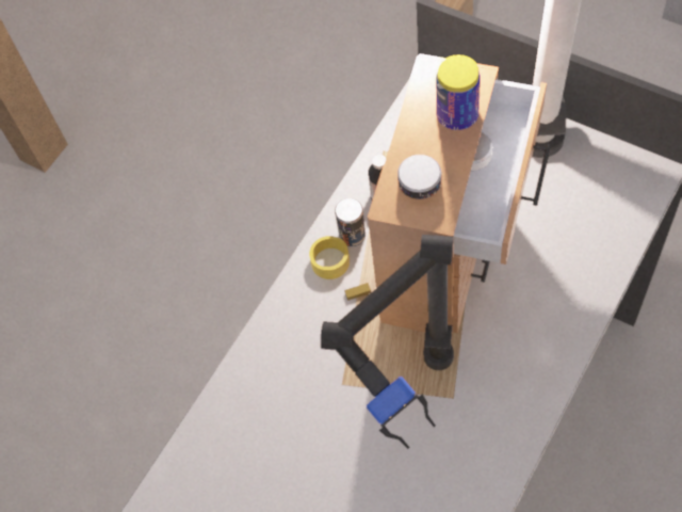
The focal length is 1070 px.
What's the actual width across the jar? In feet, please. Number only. 0.3
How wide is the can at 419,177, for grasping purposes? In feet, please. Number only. 0.3
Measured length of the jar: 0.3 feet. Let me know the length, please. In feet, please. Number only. 0.3
